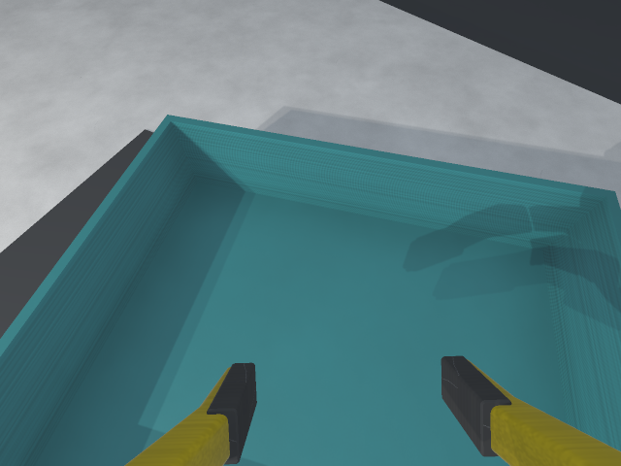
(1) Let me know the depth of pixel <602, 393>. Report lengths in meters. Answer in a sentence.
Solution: It's roughly 0.16 metres from the lens.
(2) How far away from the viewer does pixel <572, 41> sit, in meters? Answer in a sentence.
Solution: Pixel <572, 41> sits about 1.751 metres away.
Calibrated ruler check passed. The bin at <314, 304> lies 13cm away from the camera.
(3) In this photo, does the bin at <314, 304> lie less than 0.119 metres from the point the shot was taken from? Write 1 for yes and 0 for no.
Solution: 0
